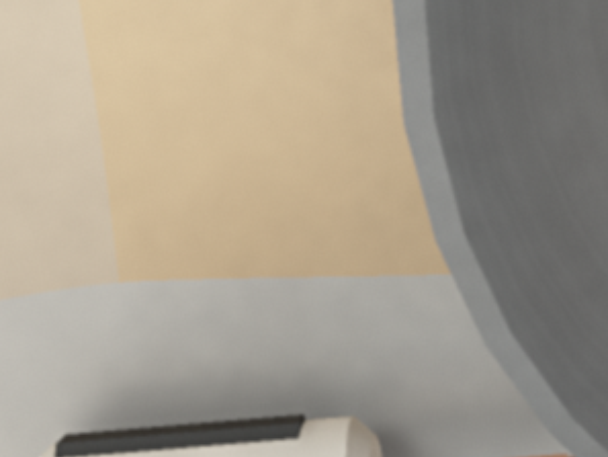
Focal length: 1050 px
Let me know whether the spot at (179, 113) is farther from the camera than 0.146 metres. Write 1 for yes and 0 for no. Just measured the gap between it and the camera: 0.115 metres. 0
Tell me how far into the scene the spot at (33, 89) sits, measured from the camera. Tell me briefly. Depth: 0.116 metres.
